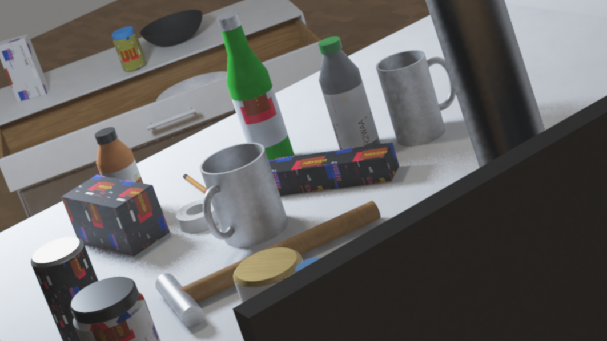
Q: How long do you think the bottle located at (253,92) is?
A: roughly 0.22 m
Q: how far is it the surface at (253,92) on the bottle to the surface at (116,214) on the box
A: roughly 0.26 m
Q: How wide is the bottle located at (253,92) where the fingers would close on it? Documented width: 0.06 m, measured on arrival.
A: 0.06 m
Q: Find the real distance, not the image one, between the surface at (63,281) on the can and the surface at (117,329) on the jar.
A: roughly 0.2 m
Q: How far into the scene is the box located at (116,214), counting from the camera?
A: roughly 1.75 m
